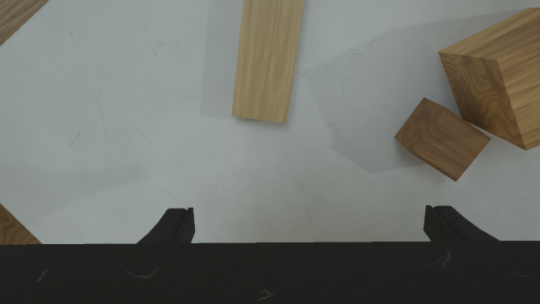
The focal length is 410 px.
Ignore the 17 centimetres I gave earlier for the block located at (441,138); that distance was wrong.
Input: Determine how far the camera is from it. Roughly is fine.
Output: 18 centimetres.
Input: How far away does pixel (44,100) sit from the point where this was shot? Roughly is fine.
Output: 21 centimetres.
